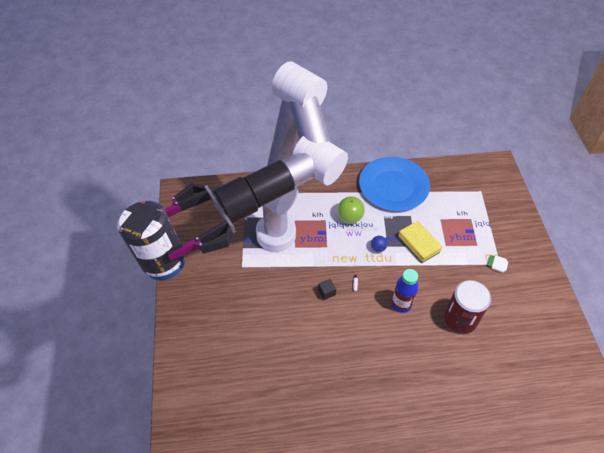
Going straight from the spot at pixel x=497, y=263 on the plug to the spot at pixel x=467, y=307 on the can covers 226 mm.
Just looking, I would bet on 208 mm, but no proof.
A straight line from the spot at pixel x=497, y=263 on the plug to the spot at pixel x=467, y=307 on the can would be 226 mm long.
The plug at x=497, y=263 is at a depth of 1320 mm.
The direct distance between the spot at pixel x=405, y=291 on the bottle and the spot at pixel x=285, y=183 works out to 364 mm.
